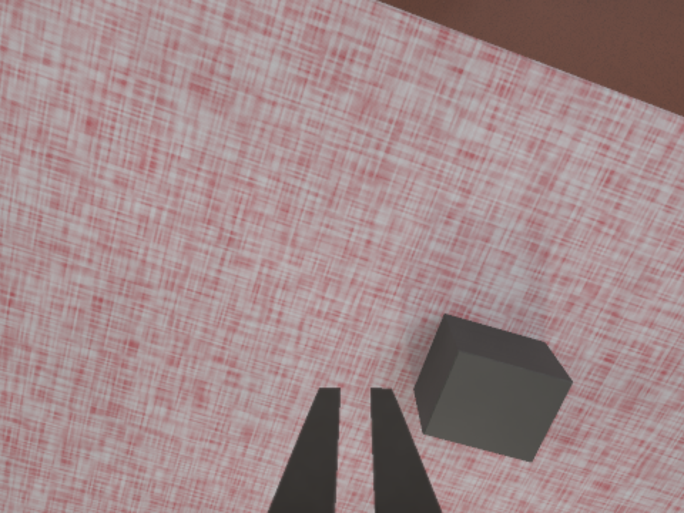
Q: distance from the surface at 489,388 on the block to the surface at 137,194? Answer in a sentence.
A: The straight-line distance between the surface at 489,388 on the block and the surface at 137,194 is 23.7 cm.
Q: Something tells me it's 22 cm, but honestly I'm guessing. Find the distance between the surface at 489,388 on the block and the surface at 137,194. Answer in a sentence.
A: The straight-line distance between the surface at 489,388 on the block and the surface at 137,194 is 23.7 cm.
